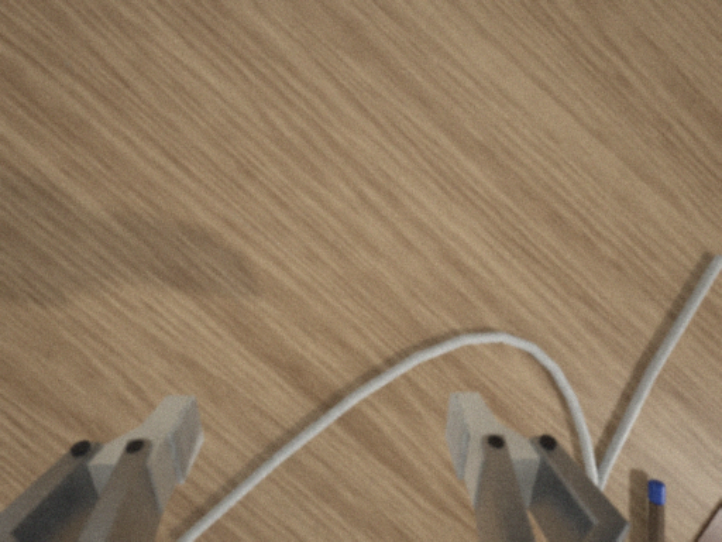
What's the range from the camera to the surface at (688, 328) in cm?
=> 21.9 cm.
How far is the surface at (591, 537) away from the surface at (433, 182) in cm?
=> 16.6 cm.
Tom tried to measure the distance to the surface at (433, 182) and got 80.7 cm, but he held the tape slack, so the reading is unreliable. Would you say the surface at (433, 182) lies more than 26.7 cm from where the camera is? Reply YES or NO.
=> NO.
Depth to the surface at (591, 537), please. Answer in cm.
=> 8.4 cm.
